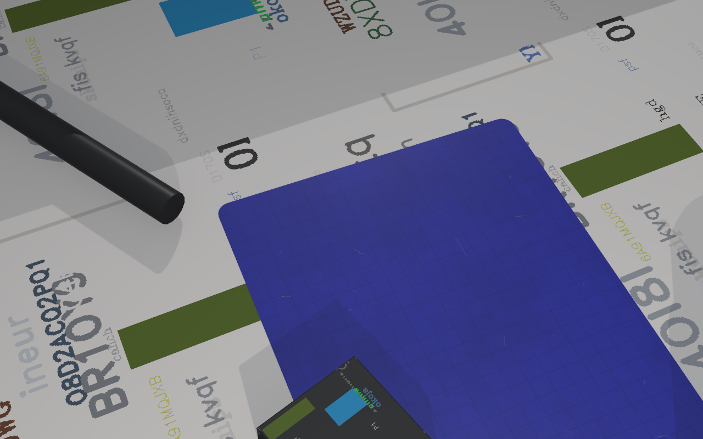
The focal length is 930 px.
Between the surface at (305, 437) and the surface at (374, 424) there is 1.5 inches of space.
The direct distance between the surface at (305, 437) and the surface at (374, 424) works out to 1.5 inches.
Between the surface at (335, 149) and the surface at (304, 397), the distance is 8 inches.
